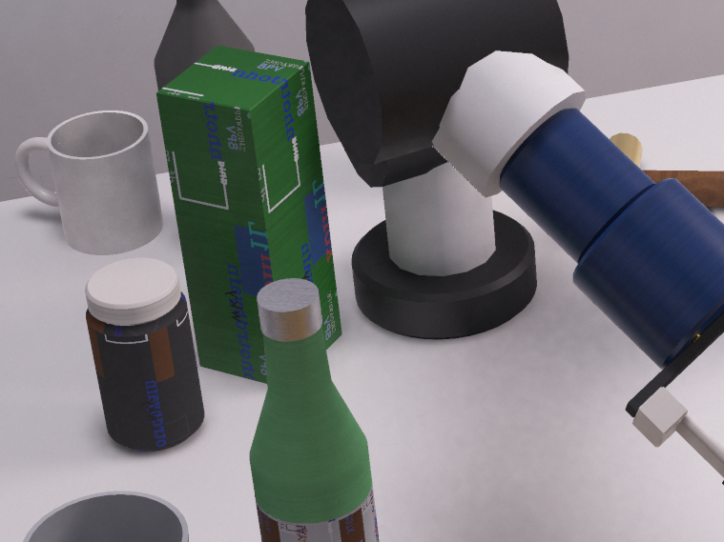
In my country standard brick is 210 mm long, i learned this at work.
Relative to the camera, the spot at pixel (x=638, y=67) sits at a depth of 1962 mm.
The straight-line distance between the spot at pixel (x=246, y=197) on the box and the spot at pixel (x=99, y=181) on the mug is 230 mm.
